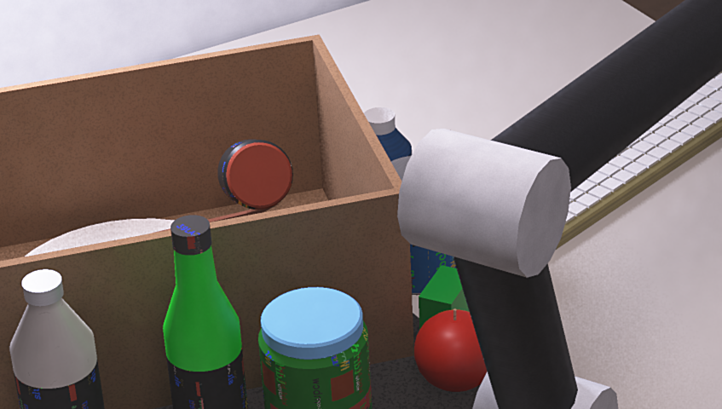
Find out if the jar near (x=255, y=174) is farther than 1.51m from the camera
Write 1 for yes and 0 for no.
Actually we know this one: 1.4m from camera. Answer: 0
